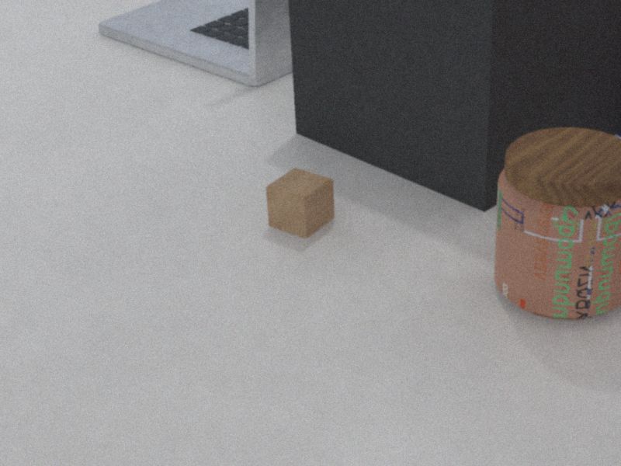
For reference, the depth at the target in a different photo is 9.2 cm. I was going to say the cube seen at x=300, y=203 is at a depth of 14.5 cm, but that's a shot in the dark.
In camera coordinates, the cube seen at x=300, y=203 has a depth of 76.3 cm.
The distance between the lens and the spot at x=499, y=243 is 68.6 cm.
